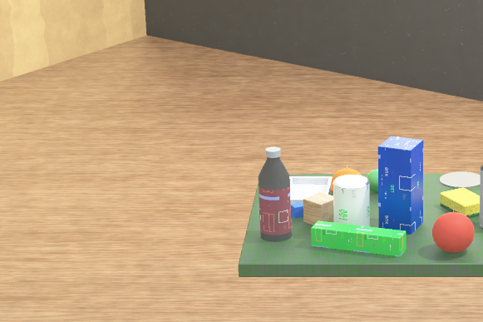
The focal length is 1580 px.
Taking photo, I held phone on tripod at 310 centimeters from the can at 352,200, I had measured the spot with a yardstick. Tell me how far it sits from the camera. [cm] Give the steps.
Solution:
Distance from the camera = 310.0 cm, as given
So the depth is 310.0 cm.
